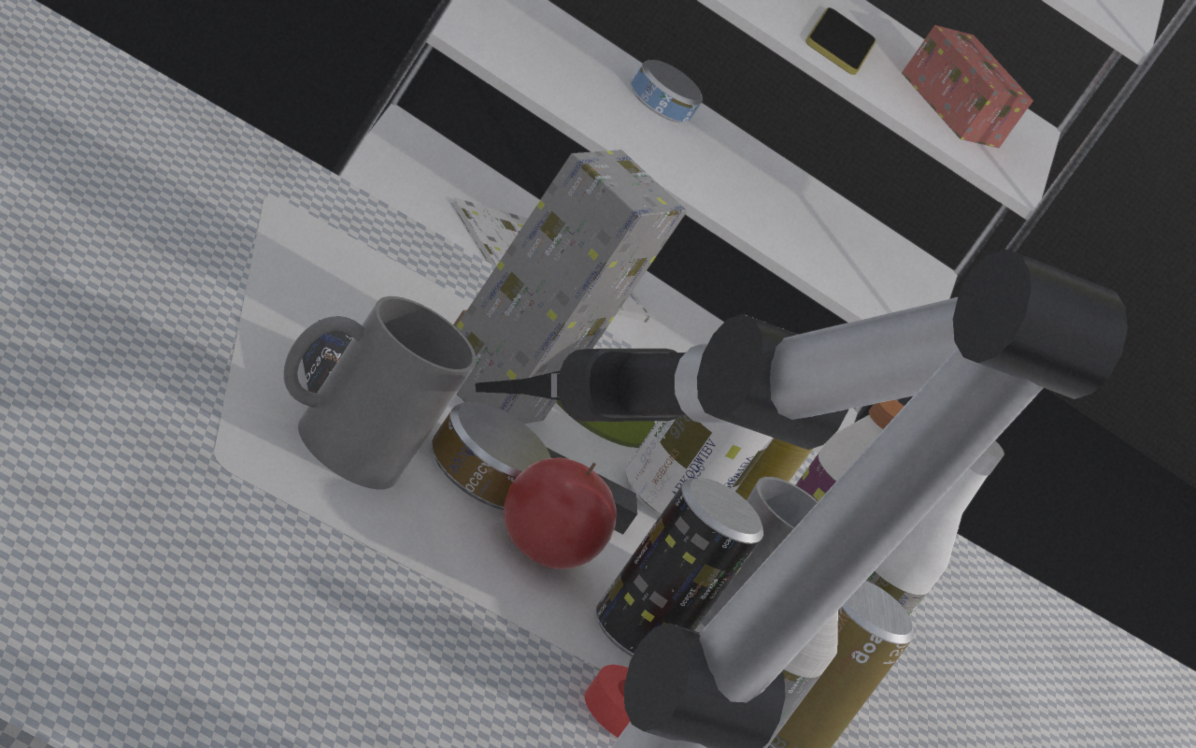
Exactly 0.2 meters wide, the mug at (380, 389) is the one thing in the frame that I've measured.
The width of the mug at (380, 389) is 0.2 meters.
